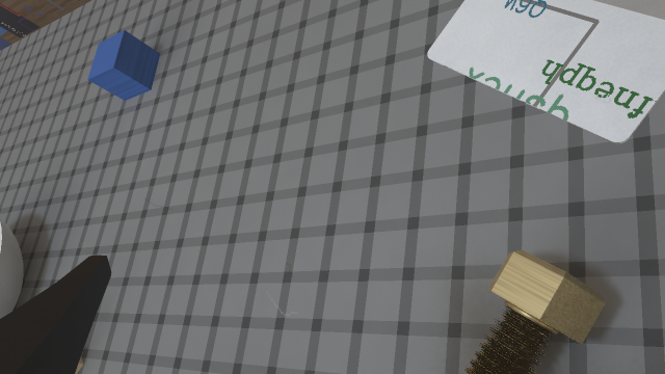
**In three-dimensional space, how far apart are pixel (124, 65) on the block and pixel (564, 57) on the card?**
approx. 24.9 centimetres

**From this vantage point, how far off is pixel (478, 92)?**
approx. 20.7 centimetres

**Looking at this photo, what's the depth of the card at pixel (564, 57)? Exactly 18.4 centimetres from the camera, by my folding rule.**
18.4 centimetres

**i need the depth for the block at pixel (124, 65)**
approx. 32.8 centimetres

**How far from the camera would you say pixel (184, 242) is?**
approx. 26.7 centimetres

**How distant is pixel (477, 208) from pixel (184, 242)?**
approx. 14.2 centimetres

